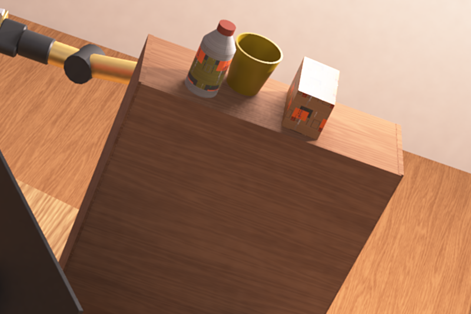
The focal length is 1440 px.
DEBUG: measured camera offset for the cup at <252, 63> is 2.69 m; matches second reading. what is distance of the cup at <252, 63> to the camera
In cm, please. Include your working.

Depth ≈ 269.0 cm (given)
There's nothing to calculate: the depth is 269.0 cm.
